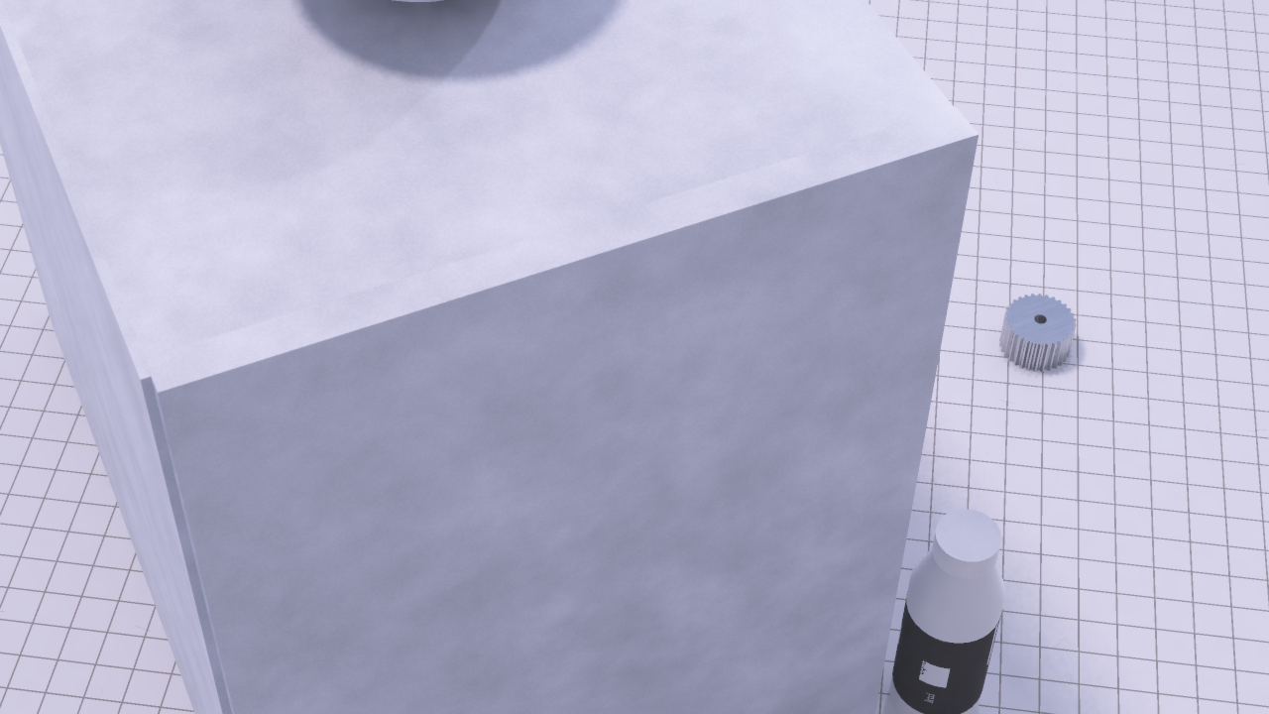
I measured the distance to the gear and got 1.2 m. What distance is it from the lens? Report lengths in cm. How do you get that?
Depth = 120.0 cm (as stated)
There's nothing to calculate: the depth is 120.0 cm.
